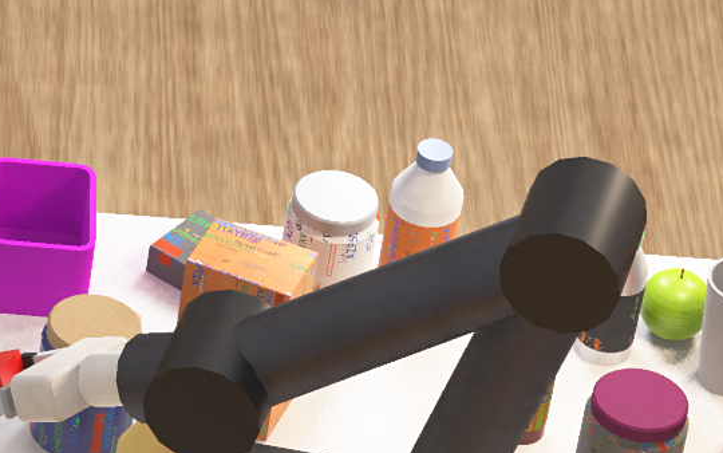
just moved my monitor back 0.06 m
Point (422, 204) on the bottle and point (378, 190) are 1.4 m apart.
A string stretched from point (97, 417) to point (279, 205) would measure 1.6 m.
